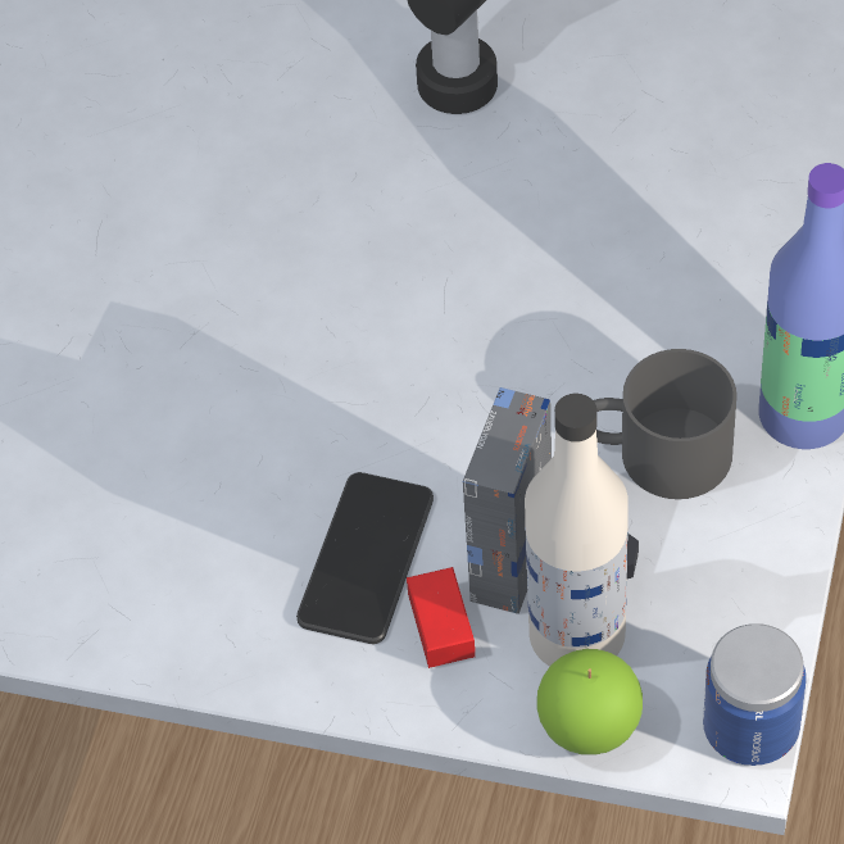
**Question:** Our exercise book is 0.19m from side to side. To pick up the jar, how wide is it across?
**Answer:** Approx. 0.07m

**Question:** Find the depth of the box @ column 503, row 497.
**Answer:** Approx. 2.12m

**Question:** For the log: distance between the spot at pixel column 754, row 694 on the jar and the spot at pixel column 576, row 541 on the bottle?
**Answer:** Approx. 0.18m

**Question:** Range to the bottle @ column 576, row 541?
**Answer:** Approx. 2.07m

